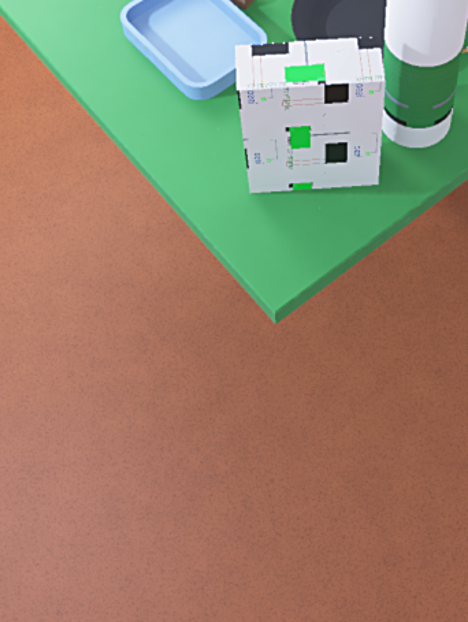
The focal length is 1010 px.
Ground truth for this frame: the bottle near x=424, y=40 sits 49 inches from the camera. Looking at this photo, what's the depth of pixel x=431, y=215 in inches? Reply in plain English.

Depth: 96 inches.

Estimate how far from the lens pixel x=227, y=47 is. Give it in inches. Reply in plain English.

61.8 inches from the camera.

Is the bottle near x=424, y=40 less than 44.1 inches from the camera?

no

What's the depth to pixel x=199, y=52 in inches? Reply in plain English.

61.8 inches.

